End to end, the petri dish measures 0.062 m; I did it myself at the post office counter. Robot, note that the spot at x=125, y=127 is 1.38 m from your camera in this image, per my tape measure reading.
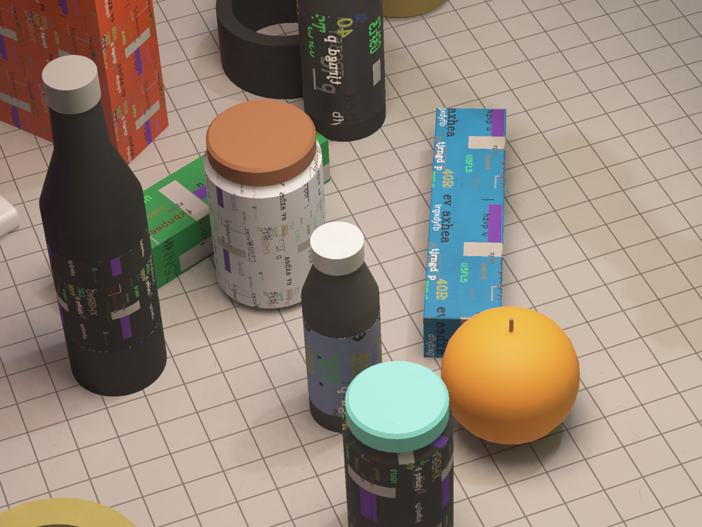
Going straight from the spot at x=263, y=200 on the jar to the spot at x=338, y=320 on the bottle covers 0.109 m.
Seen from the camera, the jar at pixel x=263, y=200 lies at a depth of 1.225 m.
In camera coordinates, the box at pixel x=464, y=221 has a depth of 1.296 m.
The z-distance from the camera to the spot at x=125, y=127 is 1.38 m.
